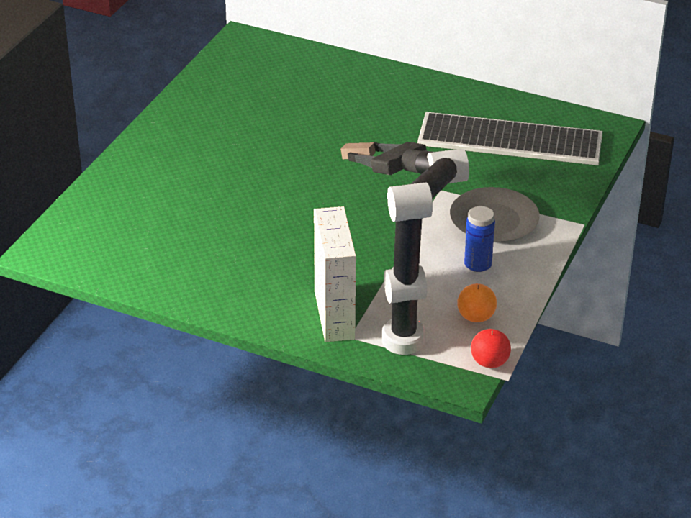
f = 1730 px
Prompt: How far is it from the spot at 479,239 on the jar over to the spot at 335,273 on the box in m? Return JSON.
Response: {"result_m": 0.39}

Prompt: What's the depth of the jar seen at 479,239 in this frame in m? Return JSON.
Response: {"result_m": 3.72}

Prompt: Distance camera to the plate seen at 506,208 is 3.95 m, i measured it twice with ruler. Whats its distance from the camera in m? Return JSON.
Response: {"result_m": 3.95}

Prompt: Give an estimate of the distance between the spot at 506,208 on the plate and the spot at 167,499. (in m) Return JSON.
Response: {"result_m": 1.11}

